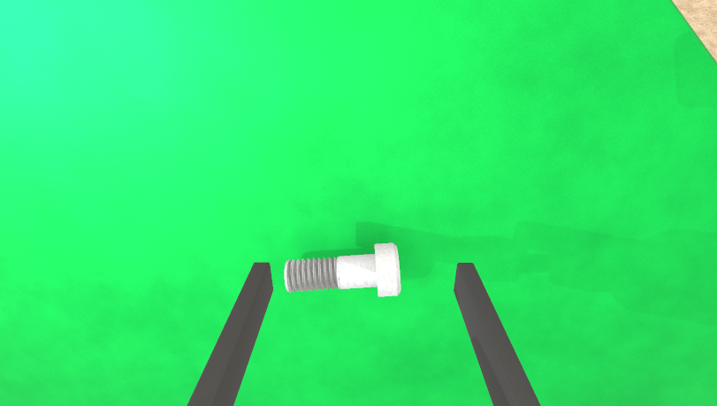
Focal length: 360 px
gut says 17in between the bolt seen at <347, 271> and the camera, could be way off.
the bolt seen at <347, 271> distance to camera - 8.2in
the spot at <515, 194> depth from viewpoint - 8.4in
